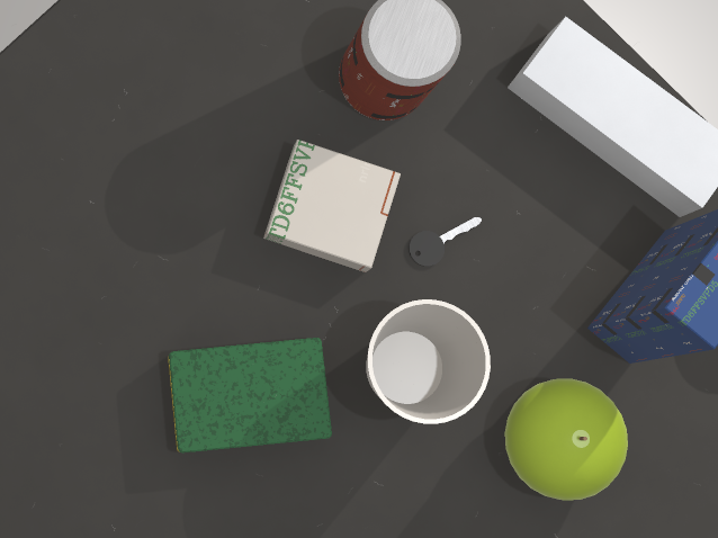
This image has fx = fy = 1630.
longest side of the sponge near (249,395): 11 cm
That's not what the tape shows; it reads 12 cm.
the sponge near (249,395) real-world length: 12 cm
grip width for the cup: 9 cm
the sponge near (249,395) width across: 8 cm
